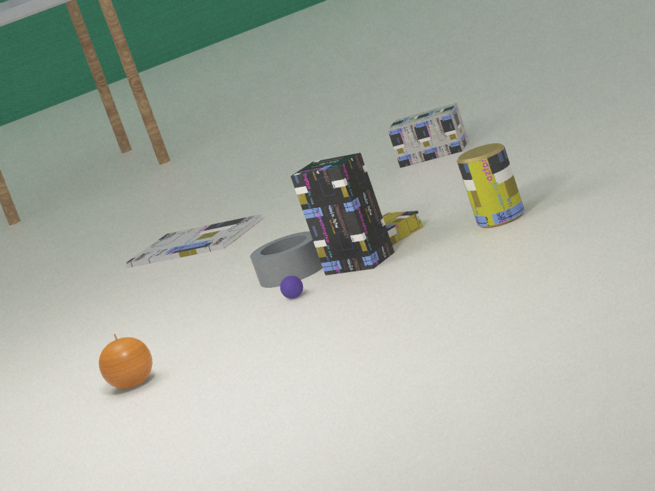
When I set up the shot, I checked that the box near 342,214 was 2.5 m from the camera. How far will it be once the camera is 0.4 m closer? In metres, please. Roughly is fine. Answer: Going by the figure you gave, it's 2.1 m.
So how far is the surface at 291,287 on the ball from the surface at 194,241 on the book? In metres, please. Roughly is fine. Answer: It comes to 0.6 m.
